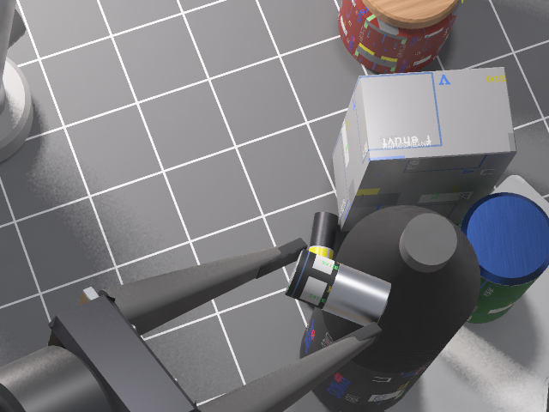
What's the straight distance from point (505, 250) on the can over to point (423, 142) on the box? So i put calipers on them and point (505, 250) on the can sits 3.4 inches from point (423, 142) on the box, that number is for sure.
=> I'll go with the given 3.4 inches.
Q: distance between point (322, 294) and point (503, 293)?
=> It comes to 10.9 inches.
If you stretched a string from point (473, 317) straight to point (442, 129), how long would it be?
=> Straight line: 6.2 inches.
